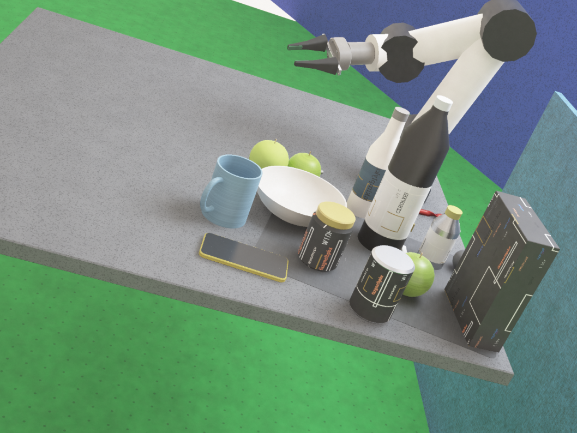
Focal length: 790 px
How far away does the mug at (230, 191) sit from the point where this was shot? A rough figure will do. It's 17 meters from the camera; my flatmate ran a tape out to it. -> I think there's been a mix-up: it looks like 1.3 meters, not 17 meters.
